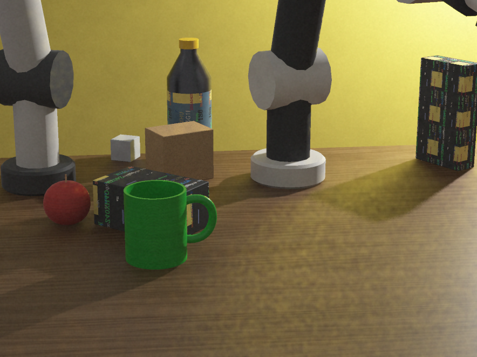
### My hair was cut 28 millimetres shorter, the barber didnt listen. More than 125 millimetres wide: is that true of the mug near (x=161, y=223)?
no

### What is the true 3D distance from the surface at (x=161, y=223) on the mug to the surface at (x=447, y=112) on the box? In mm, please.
574 millimetres

